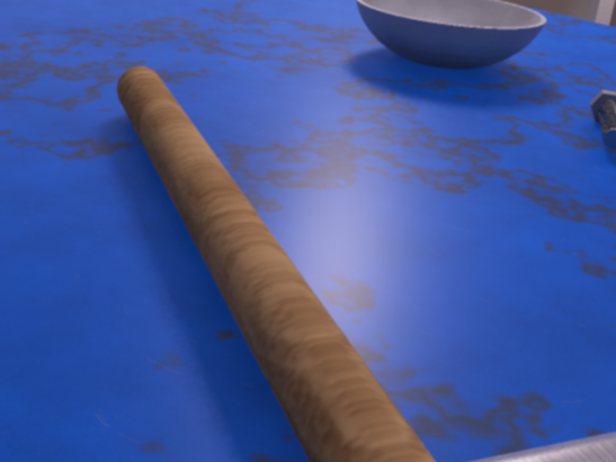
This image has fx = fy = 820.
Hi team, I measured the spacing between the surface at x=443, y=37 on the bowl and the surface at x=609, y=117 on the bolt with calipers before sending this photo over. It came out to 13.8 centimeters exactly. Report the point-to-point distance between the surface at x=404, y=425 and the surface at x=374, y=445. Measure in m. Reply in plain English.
Straight line: 0.012 m.

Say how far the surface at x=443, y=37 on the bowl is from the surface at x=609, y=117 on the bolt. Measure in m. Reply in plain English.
I get 0.138 m.

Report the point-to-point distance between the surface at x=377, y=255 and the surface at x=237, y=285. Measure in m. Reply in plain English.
0.086 m

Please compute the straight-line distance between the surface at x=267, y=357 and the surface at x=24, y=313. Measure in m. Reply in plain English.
It comes to 0.088 m.

